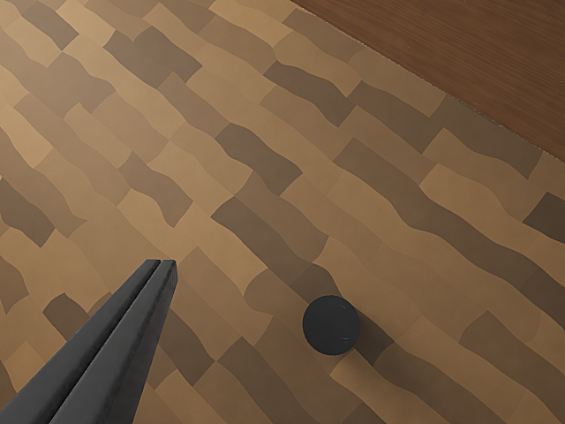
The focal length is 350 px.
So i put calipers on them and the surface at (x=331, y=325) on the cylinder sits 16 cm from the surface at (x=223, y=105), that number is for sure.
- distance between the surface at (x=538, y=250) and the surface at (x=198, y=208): 19.4 cm
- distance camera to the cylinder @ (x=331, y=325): 16.1 cm
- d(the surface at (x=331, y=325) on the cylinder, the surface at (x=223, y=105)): 16 cm
